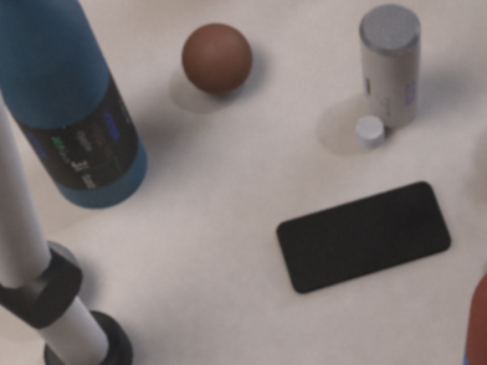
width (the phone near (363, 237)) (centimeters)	7
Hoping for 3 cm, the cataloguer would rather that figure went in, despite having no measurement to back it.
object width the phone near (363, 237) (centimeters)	7
